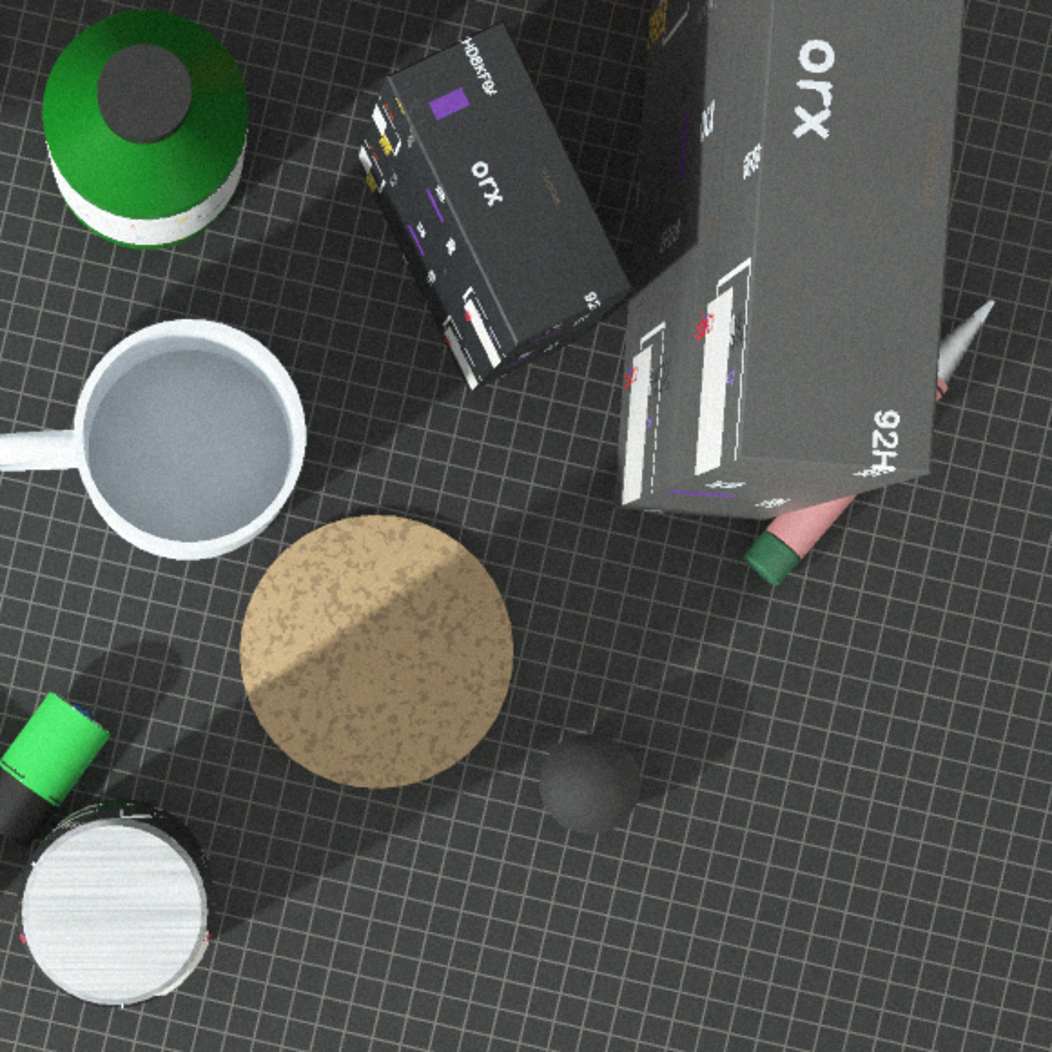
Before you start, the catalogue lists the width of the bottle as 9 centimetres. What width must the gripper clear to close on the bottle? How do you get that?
Physical size: about 9.0 cm (given)
No estimate is needed, so the answer is 9.0 cm.
